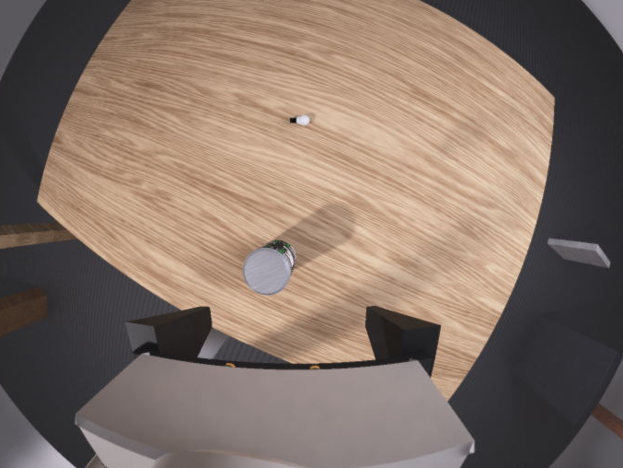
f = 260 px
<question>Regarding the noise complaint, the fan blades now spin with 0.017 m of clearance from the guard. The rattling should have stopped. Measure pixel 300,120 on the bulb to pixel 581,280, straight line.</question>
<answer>approx. 2.208 m</answer>
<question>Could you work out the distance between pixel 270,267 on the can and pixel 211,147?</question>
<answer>approx. 0.272 m</answer>
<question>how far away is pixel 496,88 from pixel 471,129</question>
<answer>approx. 0.161 m</answer>
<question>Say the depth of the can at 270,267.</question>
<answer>approx. 0.334 m</answer>
